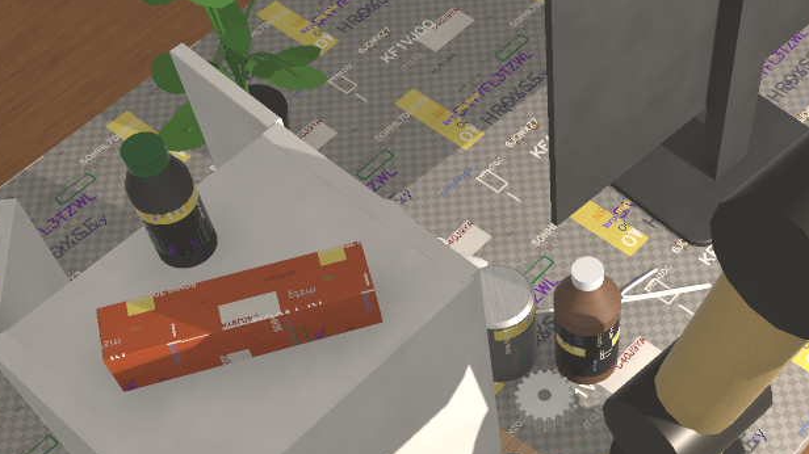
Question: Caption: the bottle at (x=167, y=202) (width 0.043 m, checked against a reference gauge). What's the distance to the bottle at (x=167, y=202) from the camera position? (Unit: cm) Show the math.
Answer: Physical size ≈ 4.3 cm (as stated)
Edges: (138, 213), (195, 185)
Size in the image = sqrt((195 - 138)^2 + (213 - 185)^2) = 64 px
Focal length ≈ 1170 px
Distance from the camera = focal length * physical size / size in the image = 1170 * 4.3 / 64 = 78.6 cm
